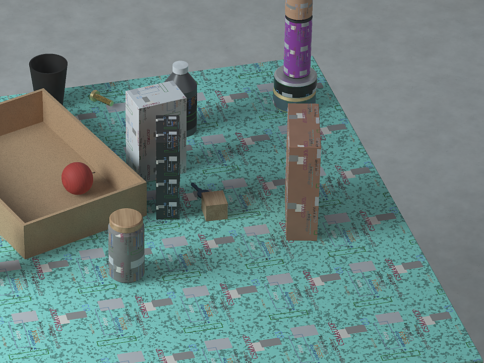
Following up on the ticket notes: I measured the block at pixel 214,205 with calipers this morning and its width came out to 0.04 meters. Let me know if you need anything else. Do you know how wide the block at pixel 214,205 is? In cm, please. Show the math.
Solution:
Actual size = 4.0 cm, as given
No estimate is needed, so the answer is 4.0 cm.
